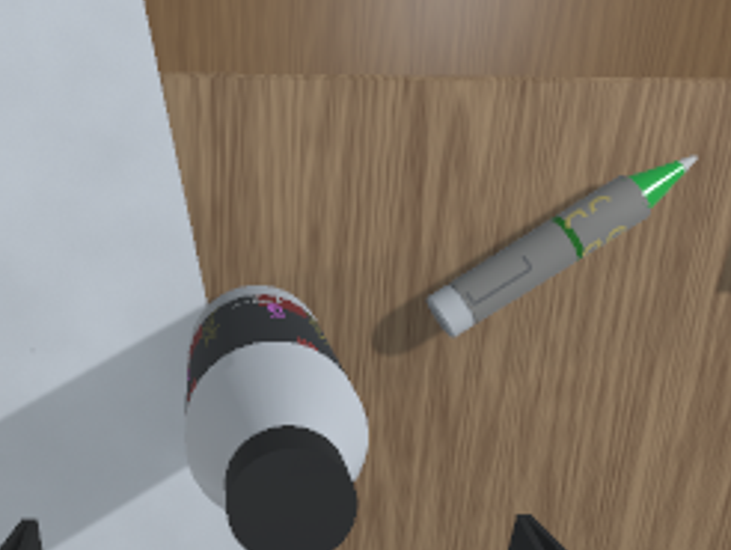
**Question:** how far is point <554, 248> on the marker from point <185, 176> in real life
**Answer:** 13 centimetres

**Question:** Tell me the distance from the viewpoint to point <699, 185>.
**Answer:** 31 centimetres

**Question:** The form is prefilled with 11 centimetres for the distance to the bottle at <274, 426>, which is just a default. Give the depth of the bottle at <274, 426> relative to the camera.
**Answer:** 18.1 centimetres

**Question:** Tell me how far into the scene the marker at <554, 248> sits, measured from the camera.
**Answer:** 28.5 centimetres

